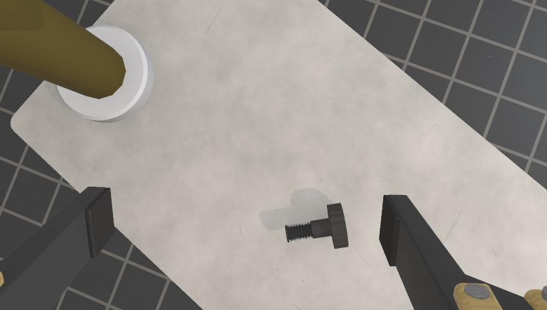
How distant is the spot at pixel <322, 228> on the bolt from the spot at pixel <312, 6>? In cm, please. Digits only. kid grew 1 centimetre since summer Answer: 20.6
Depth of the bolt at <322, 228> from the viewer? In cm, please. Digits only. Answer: 39.1
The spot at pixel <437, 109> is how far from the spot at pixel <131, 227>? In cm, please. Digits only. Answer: 30.3
